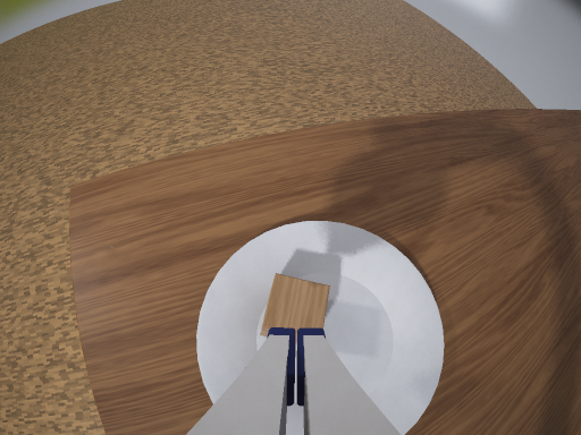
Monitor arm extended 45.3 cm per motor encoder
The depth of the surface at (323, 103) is 187 cm.
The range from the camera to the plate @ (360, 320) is 20.2 cm.
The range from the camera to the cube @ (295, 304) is 16.6 cm.
